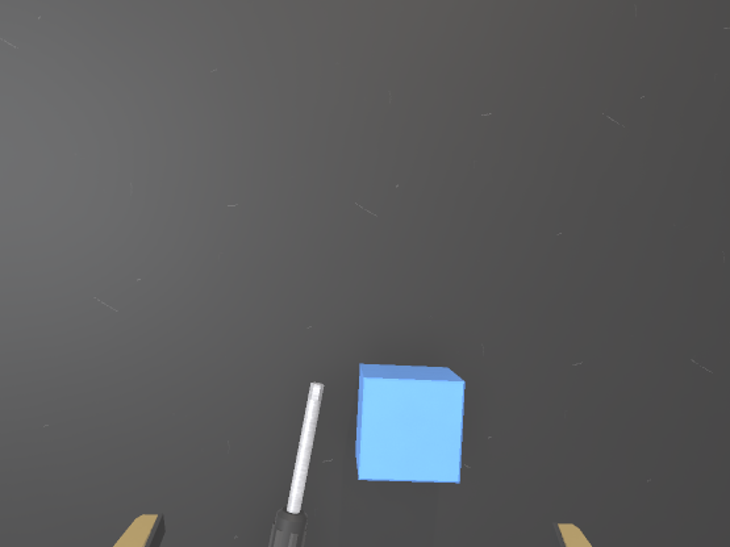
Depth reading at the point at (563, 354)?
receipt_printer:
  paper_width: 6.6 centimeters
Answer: 41.7 centimeters, roughly.
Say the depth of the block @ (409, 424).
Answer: Roughly 35.4 centimeters from the viewpoint.
